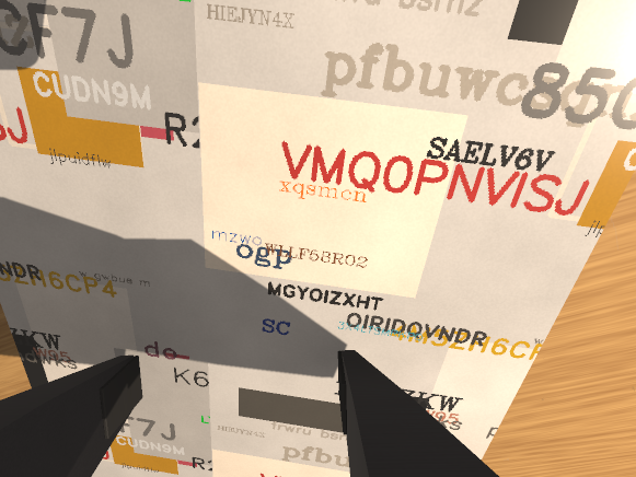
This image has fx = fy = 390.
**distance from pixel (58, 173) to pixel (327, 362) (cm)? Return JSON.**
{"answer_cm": 11.7}

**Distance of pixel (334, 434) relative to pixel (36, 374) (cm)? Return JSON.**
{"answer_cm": 13.9}

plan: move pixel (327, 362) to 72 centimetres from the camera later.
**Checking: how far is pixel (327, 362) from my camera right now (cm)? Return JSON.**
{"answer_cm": 15.4}

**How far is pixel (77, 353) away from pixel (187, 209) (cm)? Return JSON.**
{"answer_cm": 9.4}

